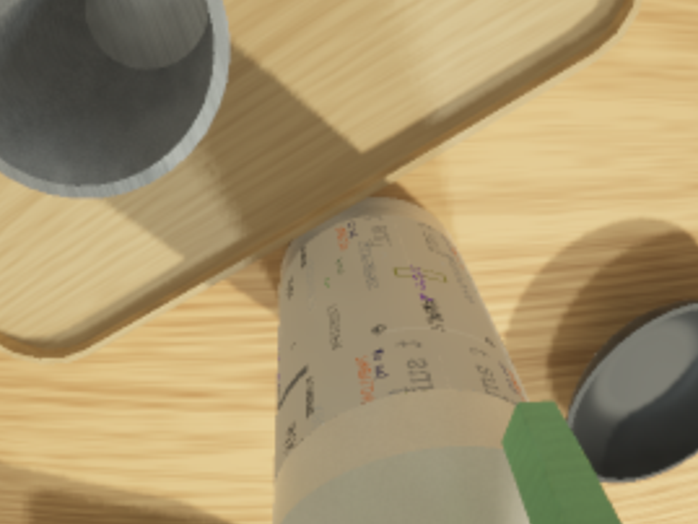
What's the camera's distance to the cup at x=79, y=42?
17 centimetres from the camera.
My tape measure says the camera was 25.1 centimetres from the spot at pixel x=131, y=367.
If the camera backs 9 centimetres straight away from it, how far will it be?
It works out to 34.1 centimetres.
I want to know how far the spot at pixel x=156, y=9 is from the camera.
It's 17.7 centimetres away.
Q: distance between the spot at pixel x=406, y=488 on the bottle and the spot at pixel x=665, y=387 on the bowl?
Straight line: 22 centimetres.
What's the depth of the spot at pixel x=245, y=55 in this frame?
19.2 centimetres from the camera.
